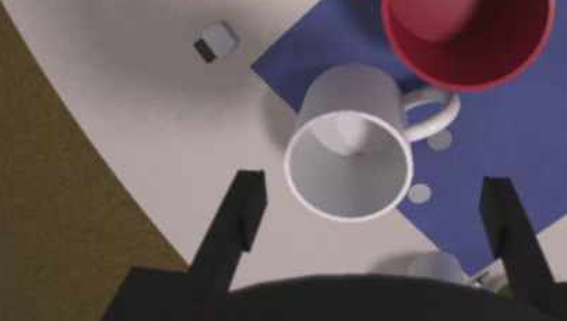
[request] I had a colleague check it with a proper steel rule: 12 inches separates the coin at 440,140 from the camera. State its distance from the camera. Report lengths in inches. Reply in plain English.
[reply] The camera is separated from the coin at 440,140 by 12 inches.
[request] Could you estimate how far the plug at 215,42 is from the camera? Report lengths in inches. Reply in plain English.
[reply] The plug at 215,42 has a depth from the camera of 11.5 inches.
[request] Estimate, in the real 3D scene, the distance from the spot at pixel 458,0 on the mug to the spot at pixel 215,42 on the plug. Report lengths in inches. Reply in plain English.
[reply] The vector from the spot at pixel 458,0 on the mug to the spot at pixel 215,42 on the plug has a length of 5.8 inches.
